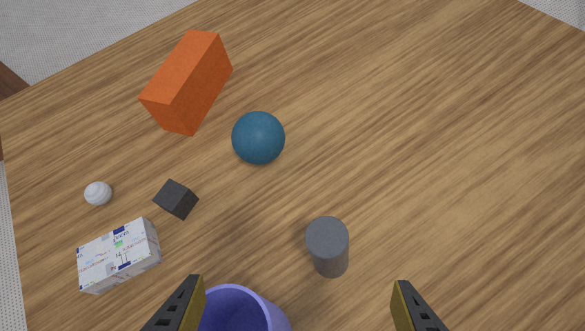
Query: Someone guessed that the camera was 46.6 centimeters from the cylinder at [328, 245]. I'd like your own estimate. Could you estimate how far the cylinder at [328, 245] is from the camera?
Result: 25.9 centimeters
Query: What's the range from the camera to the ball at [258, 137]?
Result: 35.7 centimeters
